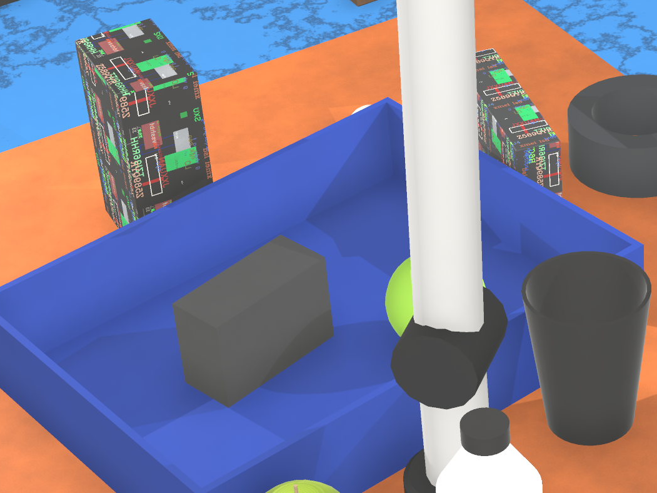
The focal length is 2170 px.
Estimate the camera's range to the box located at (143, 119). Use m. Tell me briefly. Its depth is about 1.68 metres.
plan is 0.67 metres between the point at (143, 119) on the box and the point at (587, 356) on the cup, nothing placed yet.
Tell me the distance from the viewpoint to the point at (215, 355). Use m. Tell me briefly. Looks like 1.58 metres.
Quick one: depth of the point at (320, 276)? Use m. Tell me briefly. 1.62 metres from the camera.
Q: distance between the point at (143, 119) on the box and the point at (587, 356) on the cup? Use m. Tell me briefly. Just about 0.42 metres.
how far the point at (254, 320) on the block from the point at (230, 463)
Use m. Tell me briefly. About 0.11 metres apart.
